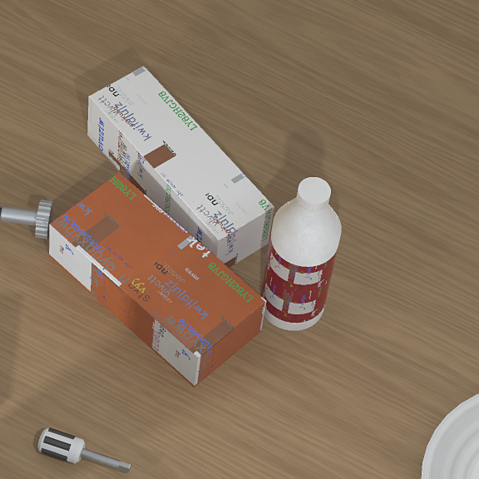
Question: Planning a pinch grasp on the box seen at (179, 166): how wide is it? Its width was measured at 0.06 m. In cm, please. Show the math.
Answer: Physical span = 6.0 cm (from the question)
Answer: 6.0 cm
